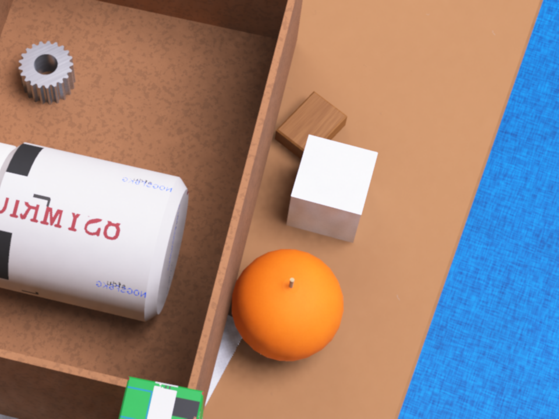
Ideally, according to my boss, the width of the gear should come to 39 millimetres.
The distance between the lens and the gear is 929 millimetres.
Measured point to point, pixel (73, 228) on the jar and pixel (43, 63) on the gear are 172 millimetres apart.
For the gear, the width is 35 millimetres.
